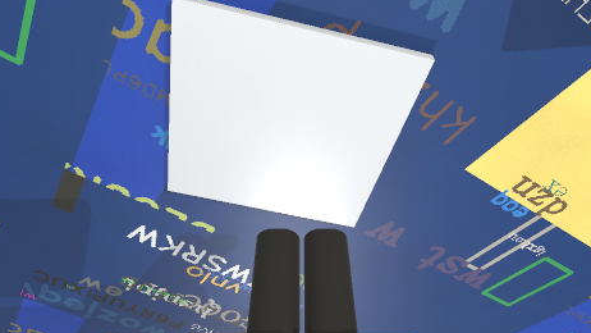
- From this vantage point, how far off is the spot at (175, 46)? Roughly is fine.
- 12 cm
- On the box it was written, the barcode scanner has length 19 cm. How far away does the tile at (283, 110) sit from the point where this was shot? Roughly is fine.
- 13 cm
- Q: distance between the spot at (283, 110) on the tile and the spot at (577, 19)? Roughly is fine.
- 9 cm
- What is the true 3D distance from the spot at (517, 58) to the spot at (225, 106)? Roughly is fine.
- 9 cm
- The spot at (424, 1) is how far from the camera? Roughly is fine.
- 11 cm
